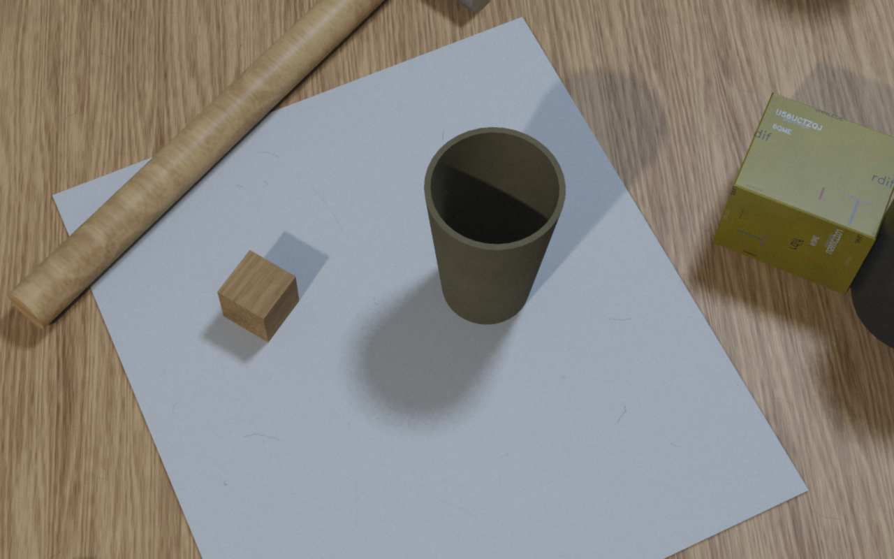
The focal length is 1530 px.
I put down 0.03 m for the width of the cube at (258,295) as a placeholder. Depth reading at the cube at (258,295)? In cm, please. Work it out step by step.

Actual size ~ 3.7 cm
Endpoints: (230, 274), (287, 316)
Size in the image = sqrt((287 - 230)**2 + (316 - 274)**2) = 71 px
Depth = focal length * actual size / size in the image = 1530 * 3.7 / 71 = 79.7 cm
